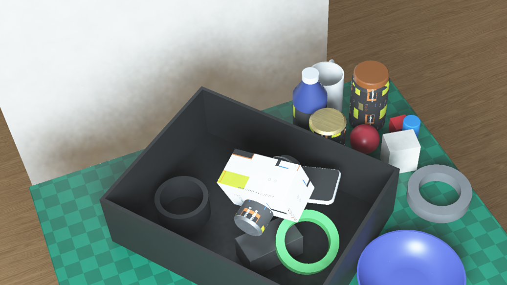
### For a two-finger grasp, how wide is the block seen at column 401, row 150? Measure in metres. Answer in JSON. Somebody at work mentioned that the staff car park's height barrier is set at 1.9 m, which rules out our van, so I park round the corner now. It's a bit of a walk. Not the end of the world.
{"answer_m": 0.08}

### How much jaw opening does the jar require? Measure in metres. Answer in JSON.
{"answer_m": 0.07}

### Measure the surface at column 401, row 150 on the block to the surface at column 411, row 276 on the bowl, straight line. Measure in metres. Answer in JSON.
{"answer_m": 0.23}

